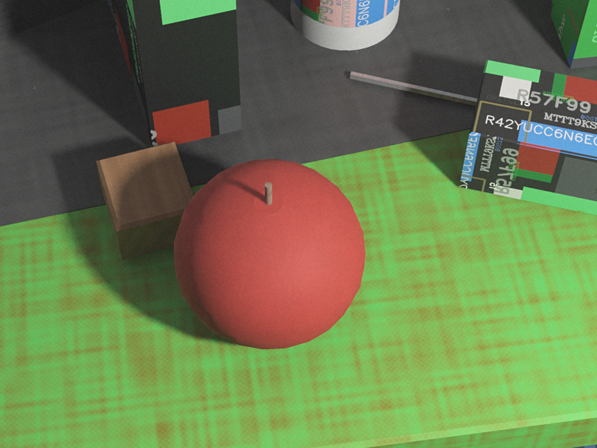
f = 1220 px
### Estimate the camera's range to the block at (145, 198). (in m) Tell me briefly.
The distance between the lens and the block at (145, 198) is 0.49 m.

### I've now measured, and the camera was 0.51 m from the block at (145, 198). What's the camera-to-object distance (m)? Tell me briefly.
The depth of the block at (145, 198) is 0.51 m.

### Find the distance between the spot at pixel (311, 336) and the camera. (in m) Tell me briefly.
The distance between the lens and the spot at pixel (311, 336) is 0.47 m.

